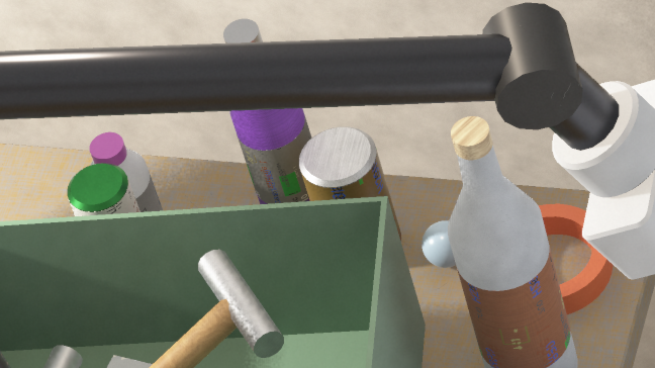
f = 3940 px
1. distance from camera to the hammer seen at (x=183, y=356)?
3.16 m.
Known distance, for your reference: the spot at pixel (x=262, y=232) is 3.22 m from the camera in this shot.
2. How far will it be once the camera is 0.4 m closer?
2.82 m.
